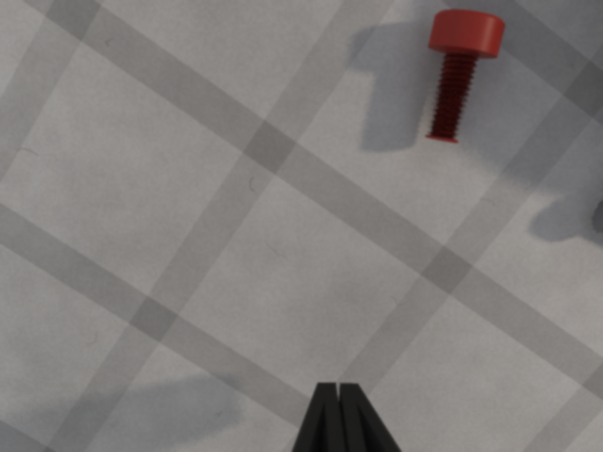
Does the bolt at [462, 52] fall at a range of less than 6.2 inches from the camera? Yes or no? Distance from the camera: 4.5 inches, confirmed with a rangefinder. yes
